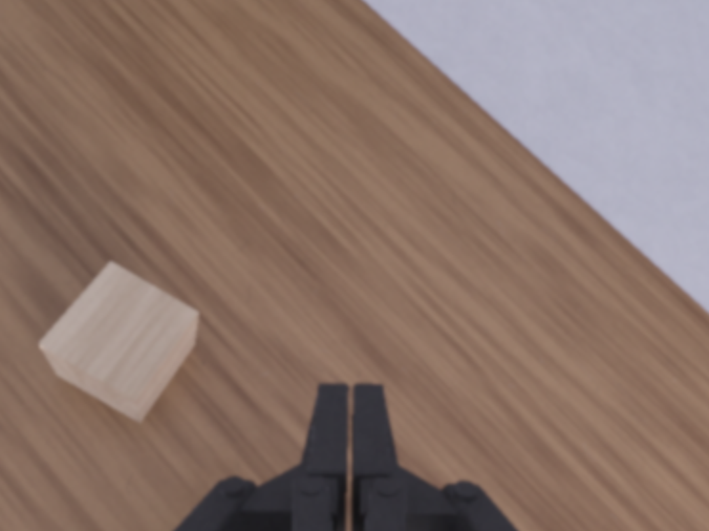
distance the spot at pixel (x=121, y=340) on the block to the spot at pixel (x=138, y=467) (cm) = 5.5
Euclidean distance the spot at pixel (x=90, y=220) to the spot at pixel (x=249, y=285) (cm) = 7.8
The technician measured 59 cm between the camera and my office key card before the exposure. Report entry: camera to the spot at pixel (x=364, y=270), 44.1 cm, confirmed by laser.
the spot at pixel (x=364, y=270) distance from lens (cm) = 44.1
